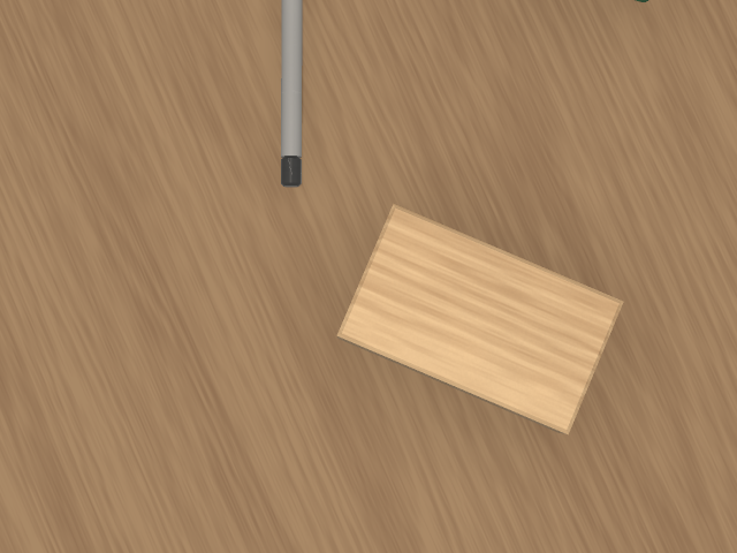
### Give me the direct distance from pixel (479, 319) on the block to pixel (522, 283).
Straight line: 2 centimeters.

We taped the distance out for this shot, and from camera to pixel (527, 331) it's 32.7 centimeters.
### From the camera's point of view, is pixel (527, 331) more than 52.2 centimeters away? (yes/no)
no

